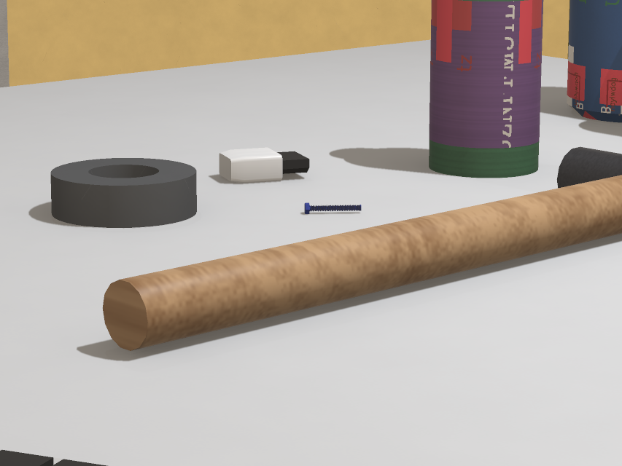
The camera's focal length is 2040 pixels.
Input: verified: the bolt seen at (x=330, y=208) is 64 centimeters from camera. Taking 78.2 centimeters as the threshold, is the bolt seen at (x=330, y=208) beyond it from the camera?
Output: No
